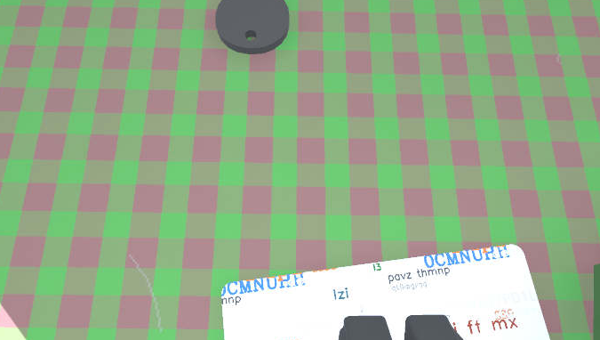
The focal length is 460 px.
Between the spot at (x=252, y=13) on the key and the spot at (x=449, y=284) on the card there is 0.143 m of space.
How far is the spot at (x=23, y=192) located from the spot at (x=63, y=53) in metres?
0.065 m.
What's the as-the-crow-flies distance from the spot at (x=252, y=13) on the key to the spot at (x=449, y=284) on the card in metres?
0.143 m.
